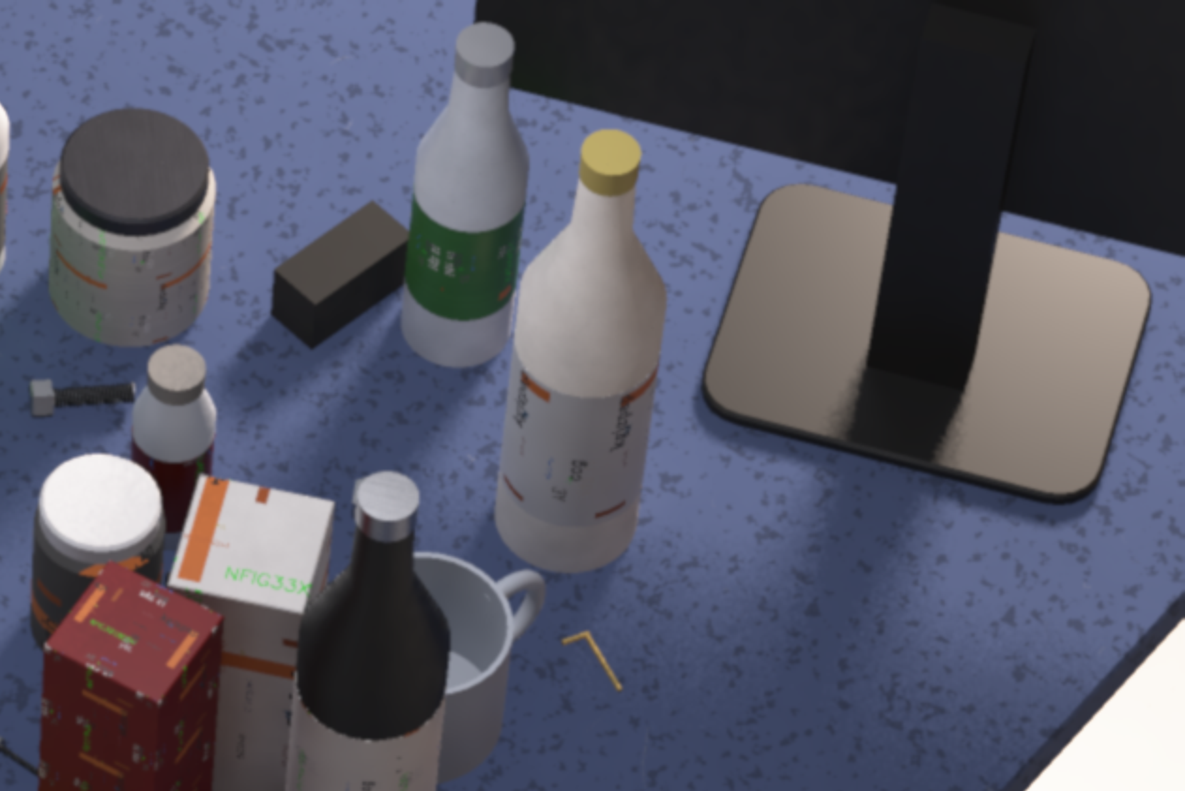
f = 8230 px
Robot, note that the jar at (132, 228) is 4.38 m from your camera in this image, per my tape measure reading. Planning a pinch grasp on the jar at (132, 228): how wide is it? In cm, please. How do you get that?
Distance from the camera ≈ 438.0 cm (as stated)
Endpoints: (52, 222), (211, 232)
Size in pixels = √((211 − 52)² + (232 − 222)²) = 159 px
Real size = distance from the camera × size in pixels / focal length = 438.0 × 159 / 8230 = 8.5 cm
